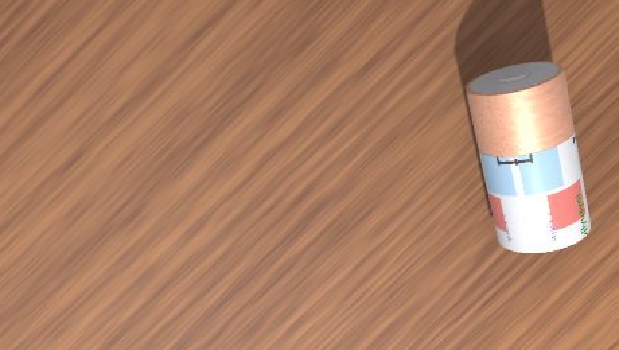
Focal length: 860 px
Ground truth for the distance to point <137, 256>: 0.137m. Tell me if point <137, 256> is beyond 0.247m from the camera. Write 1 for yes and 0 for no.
0
